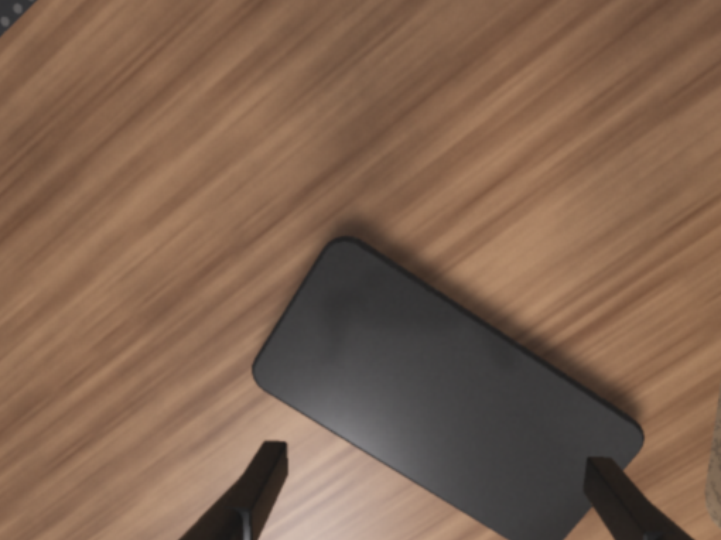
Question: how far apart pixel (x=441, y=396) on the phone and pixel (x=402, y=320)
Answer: roughly 34 mm

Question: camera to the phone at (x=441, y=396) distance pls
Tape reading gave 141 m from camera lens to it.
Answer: 141 m can't be right. It looks like about 141 mm.

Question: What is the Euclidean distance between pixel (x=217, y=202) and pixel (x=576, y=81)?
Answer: roughly 138 mm

